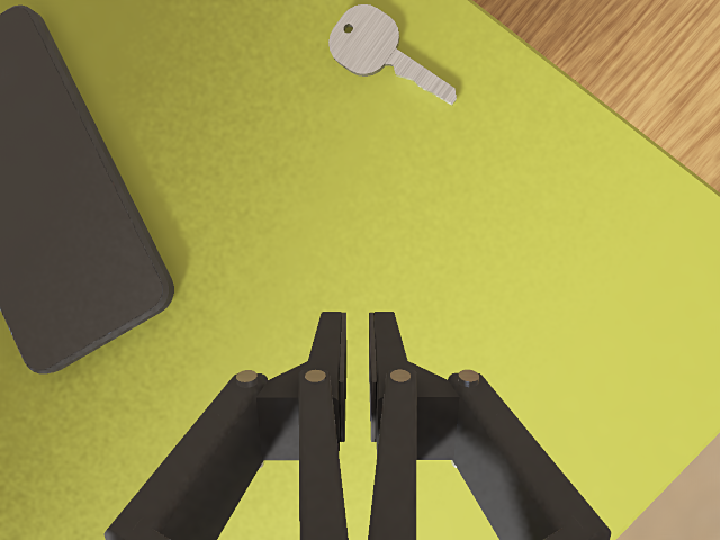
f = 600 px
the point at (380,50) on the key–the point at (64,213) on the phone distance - 15 centimetres.
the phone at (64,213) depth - 26 centimetres.
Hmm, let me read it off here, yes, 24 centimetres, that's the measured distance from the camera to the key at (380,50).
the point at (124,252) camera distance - 25 centimetres.
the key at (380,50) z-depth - 24 centimetres.
